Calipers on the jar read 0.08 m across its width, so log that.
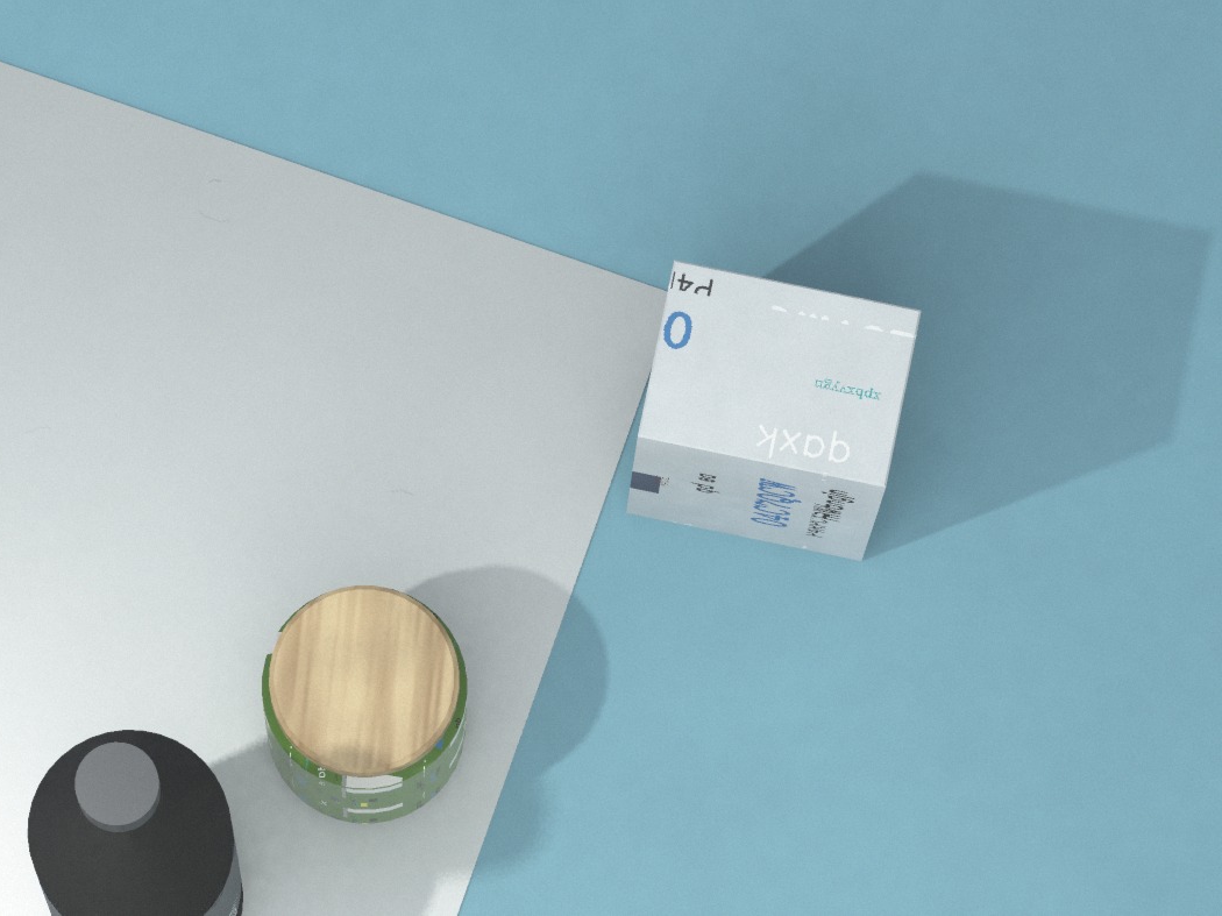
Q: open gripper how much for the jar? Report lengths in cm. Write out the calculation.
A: Physical size ≈ 8.0 cm (given)
So the width is 8.0 cm.
